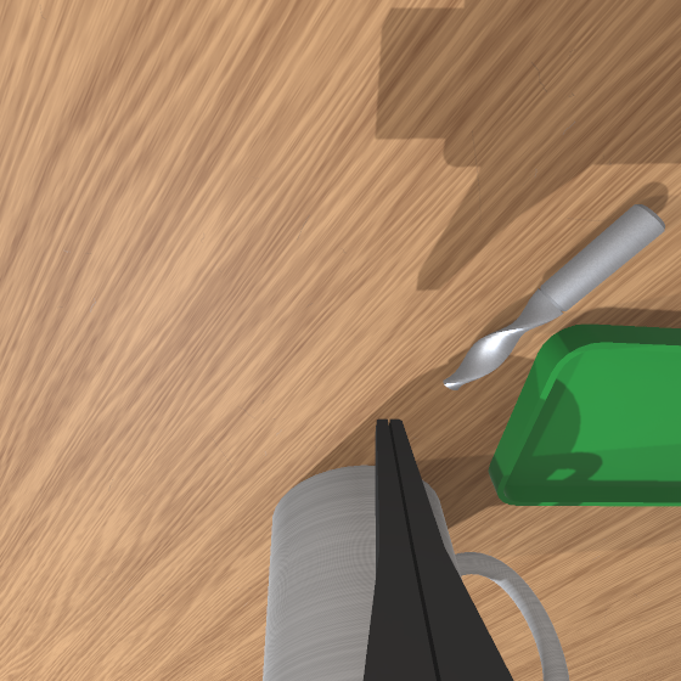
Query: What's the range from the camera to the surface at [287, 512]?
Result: 8.4 in
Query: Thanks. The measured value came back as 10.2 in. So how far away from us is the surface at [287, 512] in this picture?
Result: 10.2 in
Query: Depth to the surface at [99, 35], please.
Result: 5.5 in
